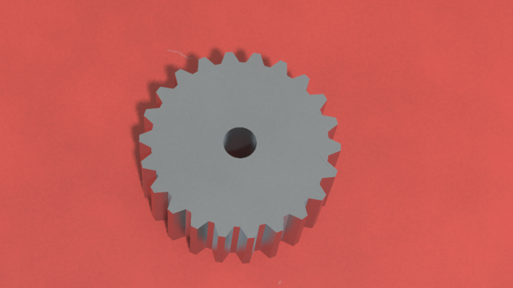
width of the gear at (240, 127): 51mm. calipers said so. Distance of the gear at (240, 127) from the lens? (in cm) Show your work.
Actual span ≈ 5.1 cm, as given
Edge pixels: (140, 155), (336, 160)
Apparent span = √((336 − 140)² + (160 − 155)²) = 196 px
Focal length ≈ 1160 px
Depth = focal length × actual span / apparent span = 1160 × 5.1 / 196 = 30.2 cm
